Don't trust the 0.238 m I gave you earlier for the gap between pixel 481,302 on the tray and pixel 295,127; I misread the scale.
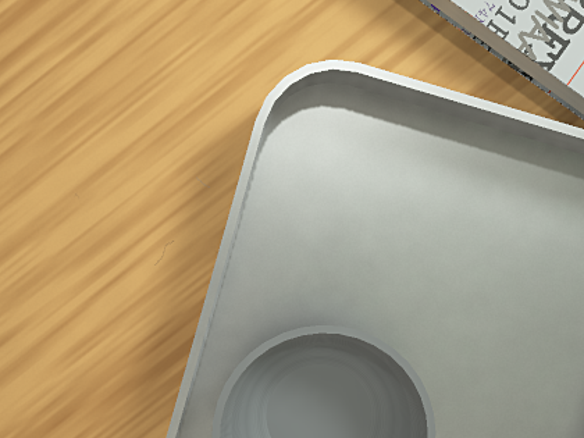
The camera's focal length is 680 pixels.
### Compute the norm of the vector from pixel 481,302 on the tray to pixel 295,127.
0.106 m

